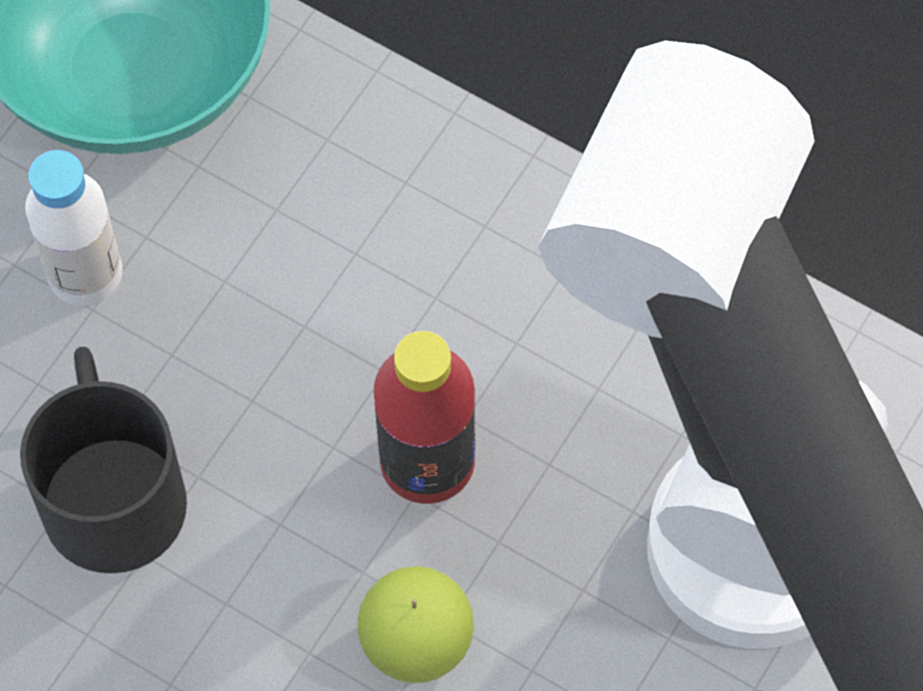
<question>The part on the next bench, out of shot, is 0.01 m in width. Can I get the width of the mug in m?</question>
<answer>0.08</answer>
